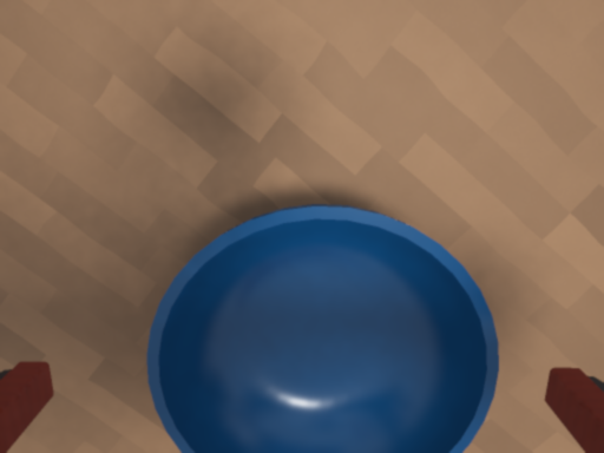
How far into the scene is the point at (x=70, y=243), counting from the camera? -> 13.9 centimeters
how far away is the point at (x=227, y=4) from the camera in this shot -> 12 centimeters
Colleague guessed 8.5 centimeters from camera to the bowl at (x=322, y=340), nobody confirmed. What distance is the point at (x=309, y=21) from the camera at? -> 12.1 centimeters
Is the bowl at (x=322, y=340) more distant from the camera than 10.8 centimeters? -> yep
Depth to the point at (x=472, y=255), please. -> 13.8 centimeters
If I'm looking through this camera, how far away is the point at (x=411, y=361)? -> 14.1 centimeters
